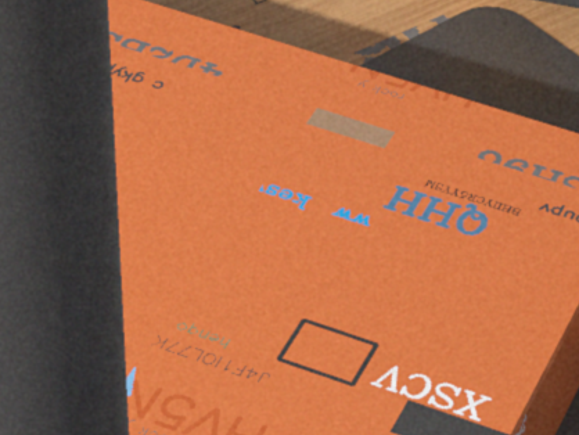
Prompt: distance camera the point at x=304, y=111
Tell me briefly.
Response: Roughly 593 millimetres.

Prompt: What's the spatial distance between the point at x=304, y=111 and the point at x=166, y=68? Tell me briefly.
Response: approx 39 millimetres

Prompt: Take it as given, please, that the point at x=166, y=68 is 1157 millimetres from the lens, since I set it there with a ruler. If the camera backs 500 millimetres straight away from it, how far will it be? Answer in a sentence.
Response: Going by the figure you gave, it's 1657 millimetres.

